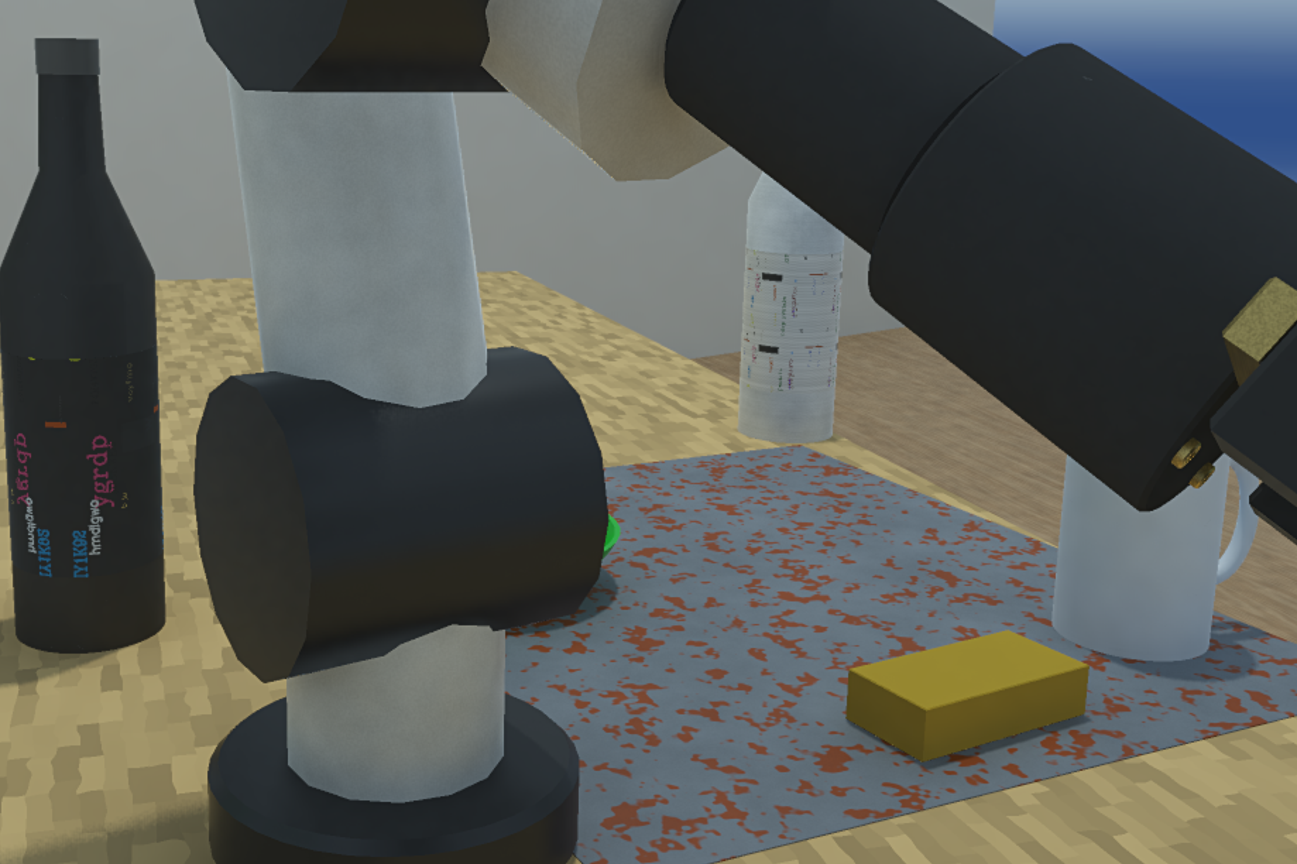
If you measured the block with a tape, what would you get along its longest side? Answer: approx. 0.113 metres
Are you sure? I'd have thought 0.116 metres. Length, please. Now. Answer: approx. 0.113 metres
